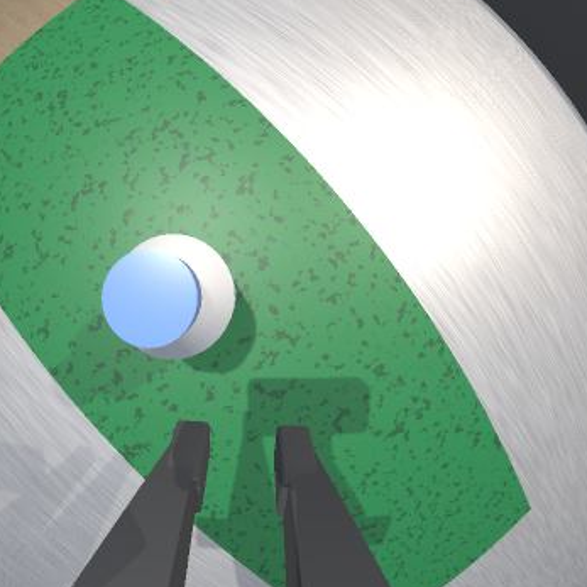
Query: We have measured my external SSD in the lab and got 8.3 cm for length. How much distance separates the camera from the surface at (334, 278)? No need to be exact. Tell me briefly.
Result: Somewhere near 23 cm.
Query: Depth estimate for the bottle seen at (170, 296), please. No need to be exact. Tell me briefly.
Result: I'd estimate 10 cm.
